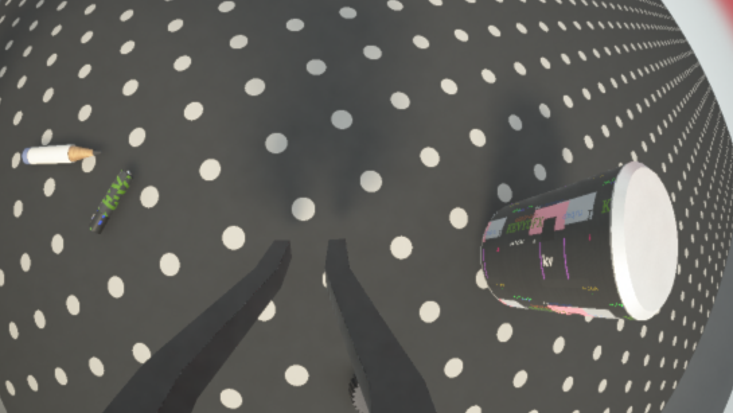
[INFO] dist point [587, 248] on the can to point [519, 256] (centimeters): 4.7
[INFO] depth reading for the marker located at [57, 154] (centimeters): 13.3
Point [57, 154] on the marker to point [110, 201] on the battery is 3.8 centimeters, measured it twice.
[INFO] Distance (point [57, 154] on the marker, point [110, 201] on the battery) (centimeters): 3.8
